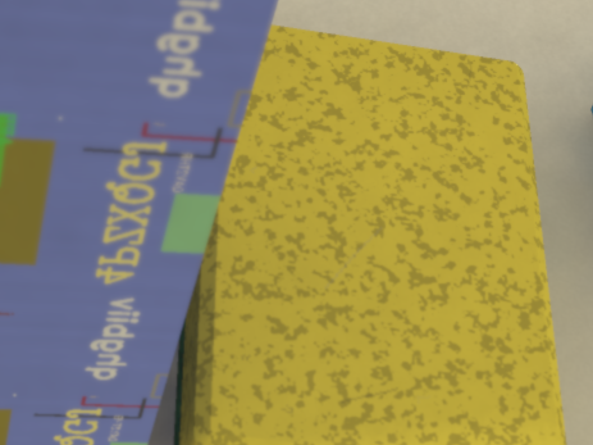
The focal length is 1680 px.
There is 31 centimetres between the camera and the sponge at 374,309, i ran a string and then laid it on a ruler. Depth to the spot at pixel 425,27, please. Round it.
40 centimetres

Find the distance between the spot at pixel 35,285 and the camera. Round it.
24 centimetres

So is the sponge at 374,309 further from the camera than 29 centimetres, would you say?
yes

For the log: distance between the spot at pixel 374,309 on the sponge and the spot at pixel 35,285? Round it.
9 centimetres

